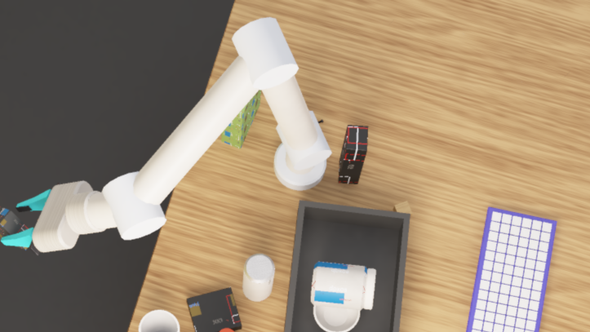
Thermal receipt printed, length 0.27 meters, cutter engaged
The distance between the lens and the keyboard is 2.9 meters.
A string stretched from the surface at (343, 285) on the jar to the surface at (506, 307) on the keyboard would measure 0.3 meters.
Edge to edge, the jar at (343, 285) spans 0.1 meters.
